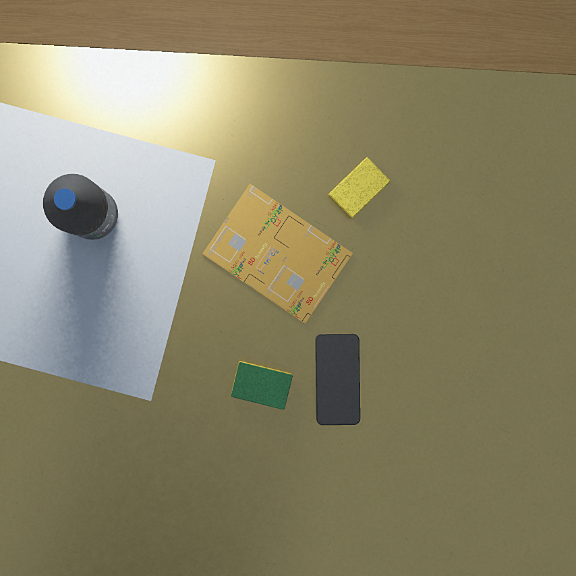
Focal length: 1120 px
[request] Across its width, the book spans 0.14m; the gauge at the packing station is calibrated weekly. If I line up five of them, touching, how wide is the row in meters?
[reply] 0.7m
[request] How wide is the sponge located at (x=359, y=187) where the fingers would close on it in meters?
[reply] roughly 0.05m
